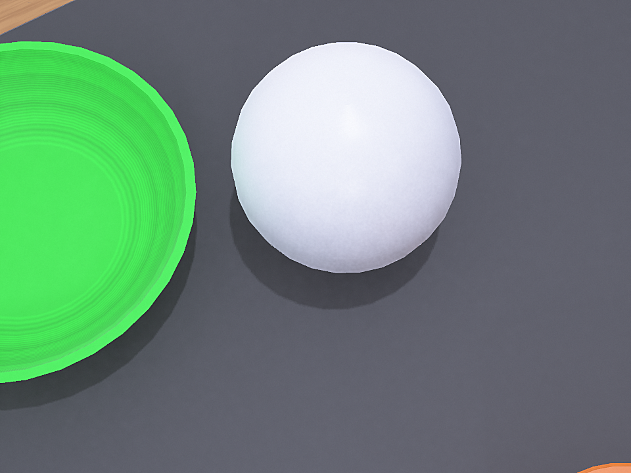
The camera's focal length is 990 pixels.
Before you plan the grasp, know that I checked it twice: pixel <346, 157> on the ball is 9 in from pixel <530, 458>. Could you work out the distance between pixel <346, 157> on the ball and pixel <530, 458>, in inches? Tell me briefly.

Measured in 3D, the distance from pixel <346, 157> on the ball to pixel <530, 458> is 9 in.

